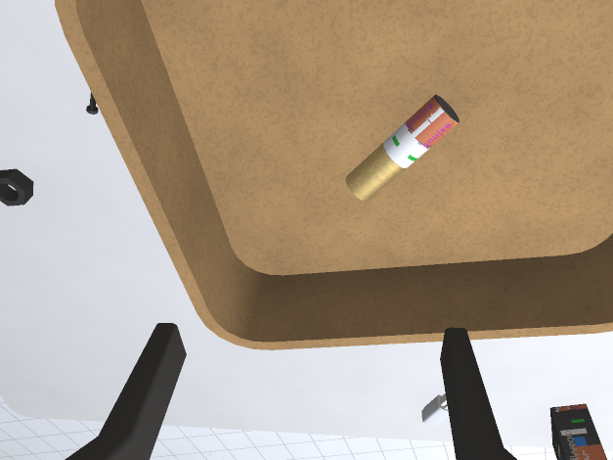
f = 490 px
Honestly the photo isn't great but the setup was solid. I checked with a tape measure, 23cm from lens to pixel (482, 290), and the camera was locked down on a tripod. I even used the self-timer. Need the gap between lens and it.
23cm
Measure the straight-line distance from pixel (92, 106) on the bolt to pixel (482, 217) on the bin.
Roughly 18cm
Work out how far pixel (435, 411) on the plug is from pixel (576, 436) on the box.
Roughly 9cm
